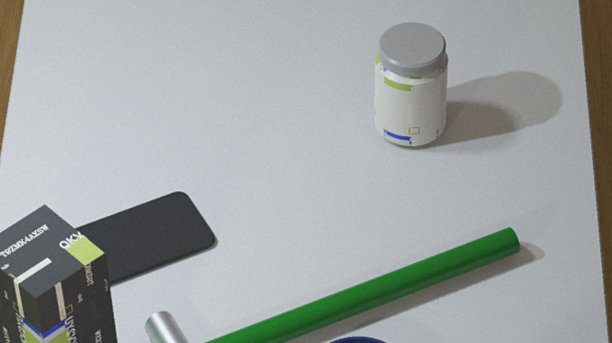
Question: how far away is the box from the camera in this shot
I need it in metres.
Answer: Along the camera's viewing axis, the box is 1.68m out.

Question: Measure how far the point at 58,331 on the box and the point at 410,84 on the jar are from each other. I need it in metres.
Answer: The point at 58,331 on the box and the point at 410,84 on the jar are 0.46m apart.

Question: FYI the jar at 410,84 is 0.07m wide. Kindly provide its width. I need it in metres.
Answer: The width across the jar at 410,84 works out to 0.07m.

